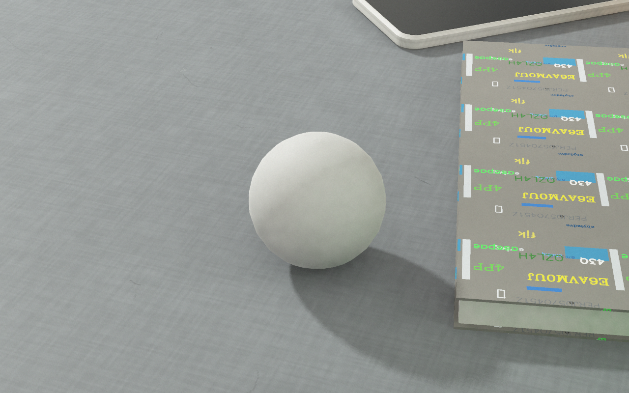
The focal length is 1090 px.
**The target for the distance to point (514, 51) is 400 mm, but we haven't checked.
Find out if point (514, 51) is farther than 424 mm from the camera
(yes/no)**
Yes.

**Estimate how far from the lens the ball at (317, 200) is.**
Roughly 360 mm.

